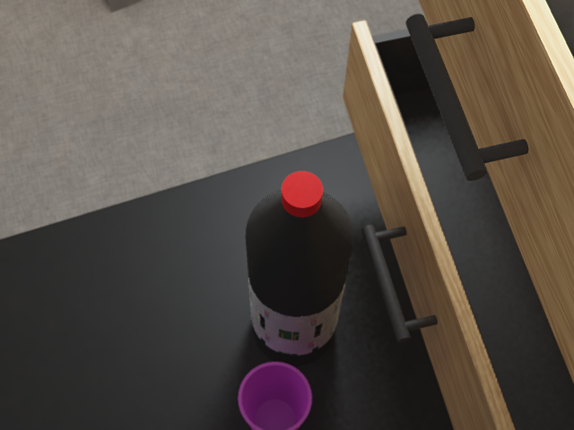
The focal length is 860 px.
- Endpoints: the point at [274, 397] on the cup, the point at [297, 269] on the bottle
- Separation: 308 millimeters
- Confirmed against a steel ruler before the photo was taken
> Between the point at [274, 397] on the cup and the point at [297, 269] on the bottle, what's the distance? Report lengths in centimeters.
30.8 centimetres
